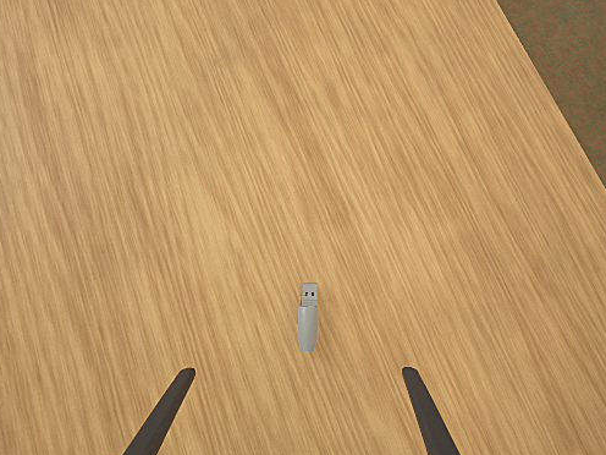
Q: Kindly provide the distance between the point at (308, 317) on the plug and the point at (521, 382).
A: approx. 13cm
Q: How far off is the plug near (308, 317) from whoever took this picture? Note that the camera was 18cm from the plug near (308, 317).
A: 18cm
